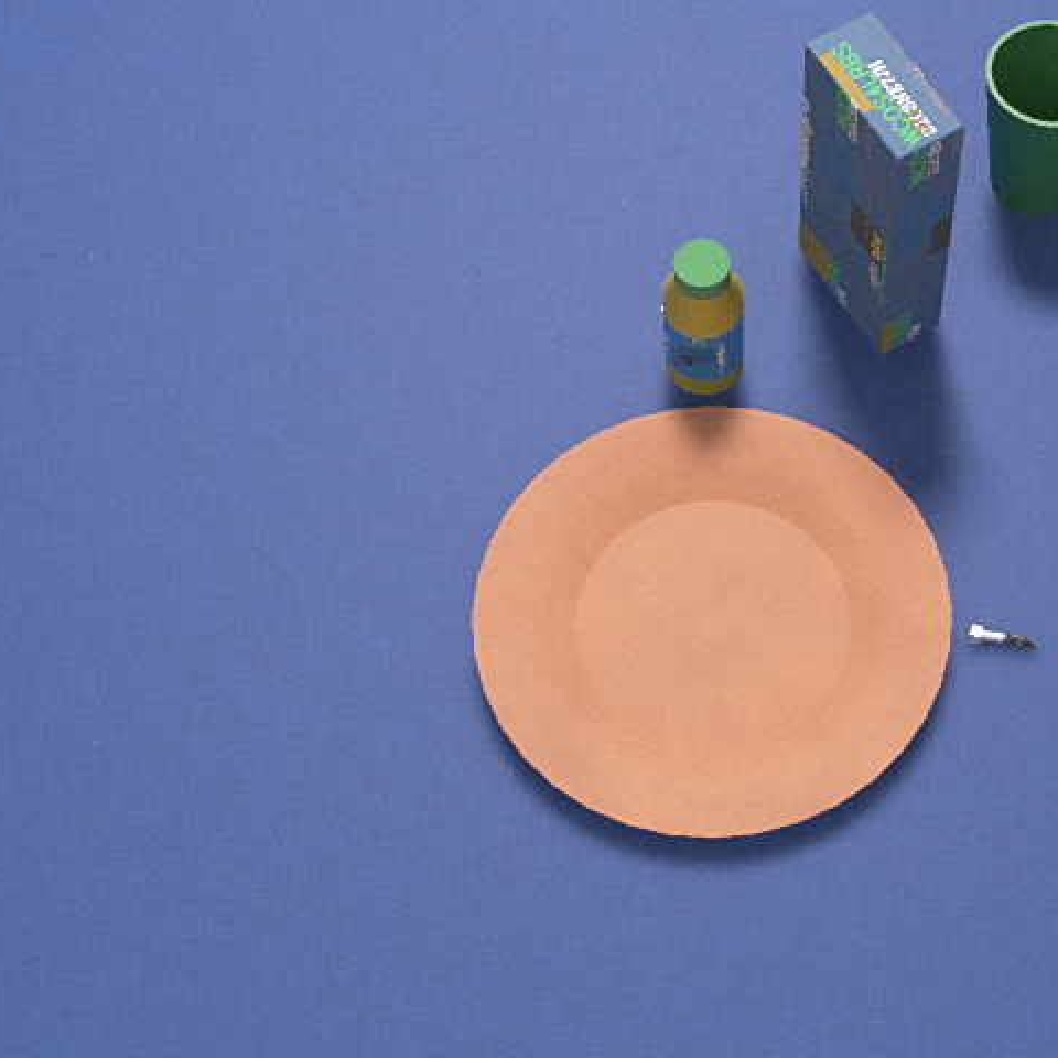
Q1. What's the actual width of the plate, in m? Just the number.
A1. 0.25

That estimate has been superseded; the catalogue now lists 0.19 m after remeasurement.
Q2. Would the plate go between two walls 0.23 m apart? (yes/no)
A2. Yes.

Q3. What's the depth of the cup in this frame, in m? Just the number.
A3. 1.06

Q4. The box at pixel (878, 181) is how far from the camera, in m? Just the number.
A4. 0.94

